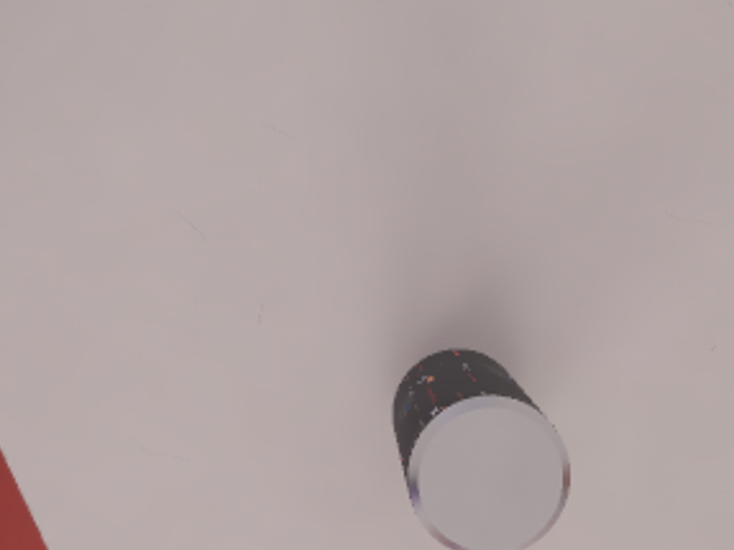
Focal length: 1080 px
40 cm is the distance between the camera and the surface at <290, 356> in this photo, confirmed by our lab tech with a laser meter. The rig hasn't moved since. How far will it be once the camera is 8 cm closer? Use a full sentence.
It works out to 32 cm.
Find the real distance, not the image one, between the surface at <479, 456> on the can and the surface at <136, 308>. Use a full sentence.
Between the surface at <479, 456> on the can and the surface at <136, 308>, the distance is 14.8 cm.
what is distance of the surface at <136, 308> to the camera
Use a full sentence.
The distance between the lens and the surface at <136, 308> is 39.7 cm.
